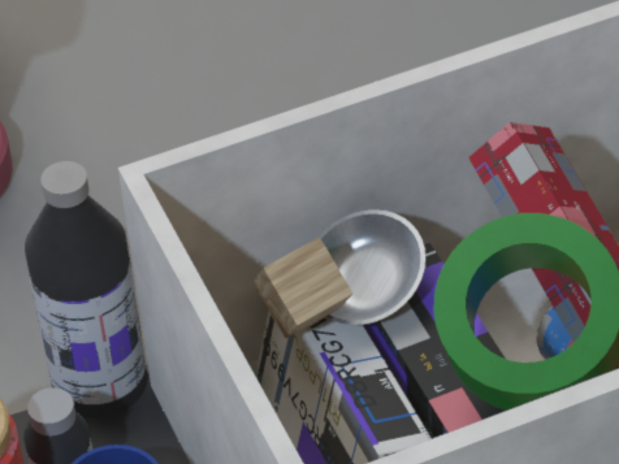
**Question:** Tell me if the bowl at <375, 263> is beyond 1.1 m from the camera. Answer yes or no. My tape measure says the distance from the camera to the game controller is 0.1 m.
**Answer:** yes

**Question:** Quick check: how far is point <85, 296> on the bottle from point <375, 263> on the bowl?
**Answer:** 0.2 m

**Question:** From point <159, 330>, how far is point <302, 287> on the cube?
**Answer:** 0.1 m

